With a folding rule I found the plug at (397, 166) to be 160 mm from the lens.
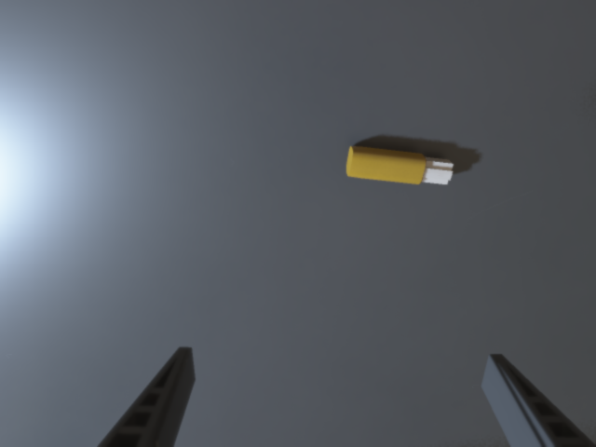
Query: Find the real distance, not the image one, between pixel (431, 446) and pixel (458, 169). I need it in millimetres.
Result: 171 mm
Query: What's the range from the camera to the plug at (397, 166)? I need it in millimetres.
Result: 160 mm
